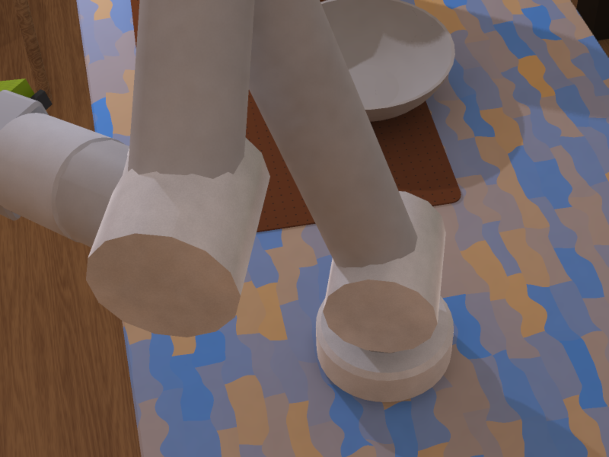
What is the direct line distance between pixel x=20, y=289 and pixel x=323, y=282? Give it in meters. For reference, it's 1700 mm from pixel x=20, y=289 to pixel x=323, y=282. 1.7 m
